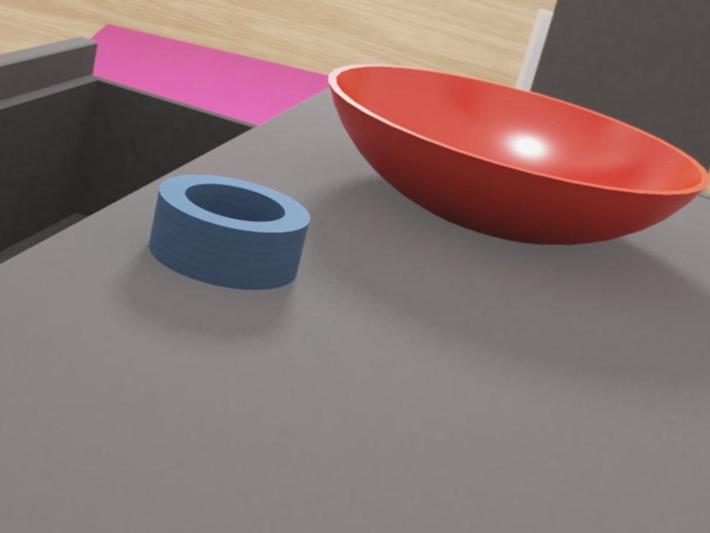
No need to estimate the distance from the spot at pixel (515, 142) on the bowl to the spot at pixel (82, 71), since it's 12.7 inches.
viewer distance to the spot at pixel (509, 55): 156 inches
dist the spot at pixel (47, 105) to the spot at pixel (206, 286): 14.7 inches
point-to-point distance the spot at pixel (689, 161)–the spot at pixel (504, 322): 7.7 inches
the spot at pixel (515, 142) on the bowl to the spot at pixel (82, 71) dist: 12.7 inches
